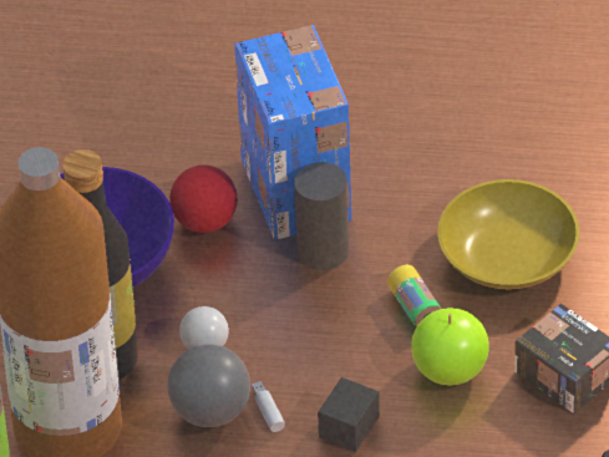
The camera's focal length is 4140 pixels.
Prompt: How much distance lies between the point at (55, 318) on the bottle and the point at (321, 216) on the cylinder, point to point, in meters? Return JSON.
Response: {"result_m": 0.31}

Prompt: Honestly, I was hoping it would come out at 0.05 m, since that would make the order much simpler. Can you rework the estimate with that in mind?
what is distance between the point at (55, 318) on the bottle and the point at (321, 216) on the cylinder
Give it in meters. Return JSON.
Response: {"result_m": 0.31}

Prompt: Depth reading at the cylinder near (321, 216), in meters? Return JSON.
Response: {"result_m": 3.39}

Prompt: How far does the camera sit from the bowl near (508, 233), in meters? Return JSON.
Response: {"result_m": 3.45}

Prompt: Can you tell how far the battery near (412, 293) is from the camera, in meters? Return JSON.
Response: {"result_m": 3.39}

